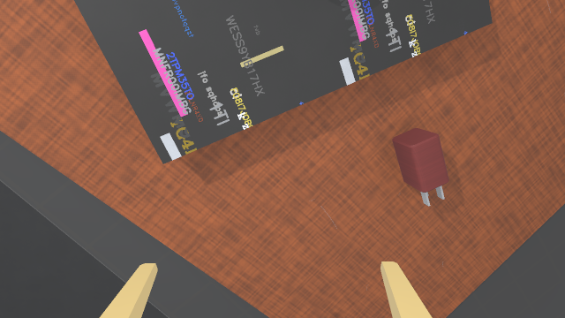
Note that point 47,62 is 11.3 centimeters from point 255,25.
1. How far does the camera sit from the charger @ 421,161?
Along the camera's viewing axis, the charger @ 421,161 is 20.3 centimeters out.
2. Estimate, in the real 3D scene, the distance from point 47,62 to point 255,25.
In the real scene, point 47,62 and point 255,25 are separated by 11.3 centimeters, point to point.
